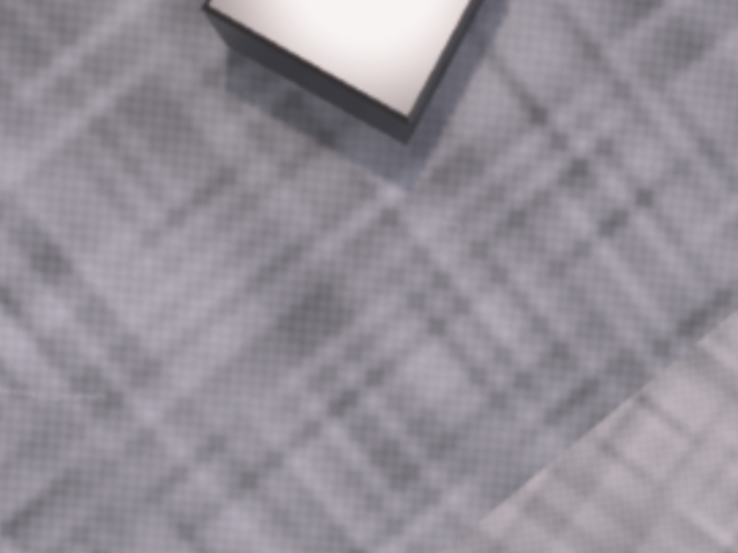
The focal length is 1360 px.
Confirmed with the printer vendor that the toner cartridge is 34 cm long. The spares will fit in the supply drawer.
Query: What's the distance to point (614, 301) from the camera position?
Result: 20.3 cm
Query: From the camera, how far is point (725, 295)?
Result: 20.3 cm
